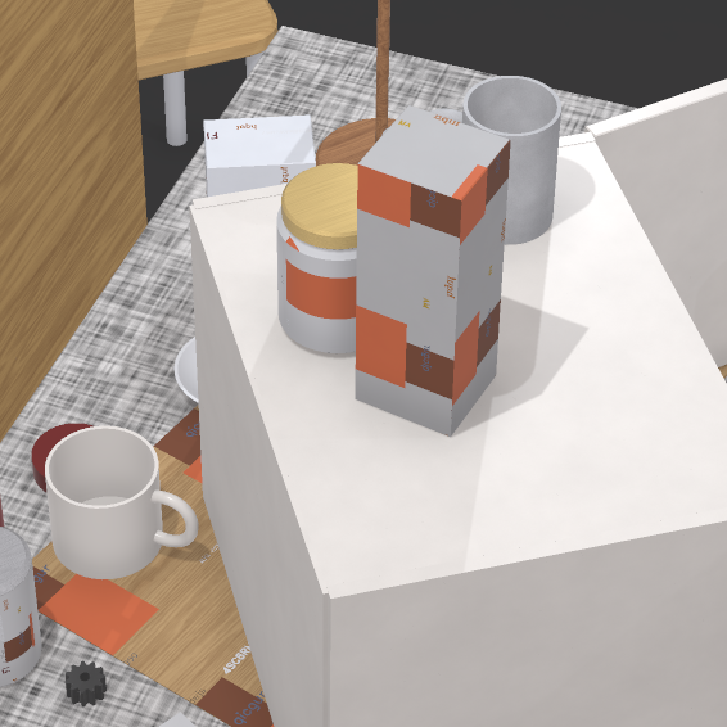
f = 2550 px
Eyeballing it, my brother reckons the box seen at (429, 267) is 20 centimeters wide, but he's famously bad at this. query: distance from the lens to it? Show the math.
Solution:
Physical size ≈ 9.6 cm
Edge pixels: (357, 266), (501, 275)
Size in the image = √((501 − 357)² + (275 − 266)²) = 144 px
Distance = focal length × physical size / size in the image = 2550 × 9.6 / 144 = 170.0 cm
